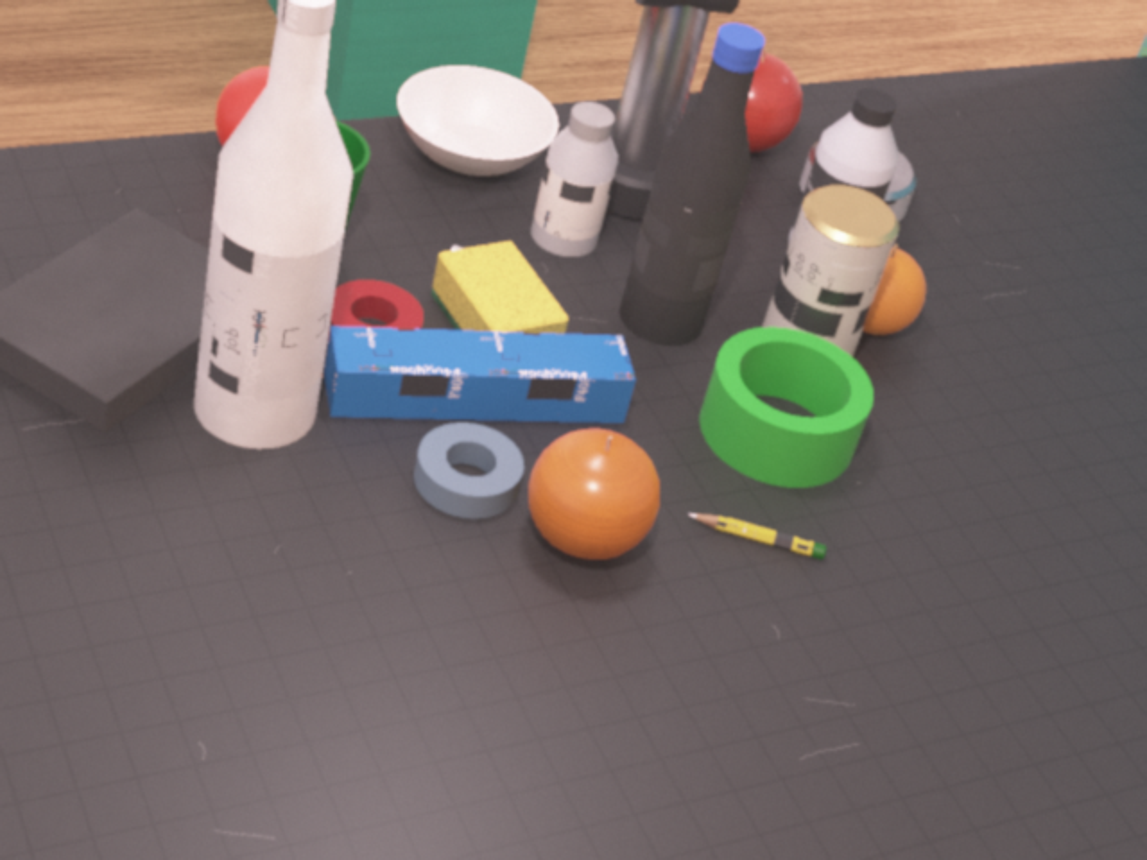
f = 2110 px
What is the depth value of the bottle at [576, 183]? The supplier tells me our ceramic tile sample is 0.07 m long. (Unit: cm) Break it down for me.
True size ≈ 11.1 cm
Edge pixels: (560, 253), (595, 104)
Apparent size = √((595 − 560)² + (253 − 104)²) = 153 px
Distance = focal length × true size ÷ apparent size = 2110 × 11.1 ÷ 153 = 153.1 cm
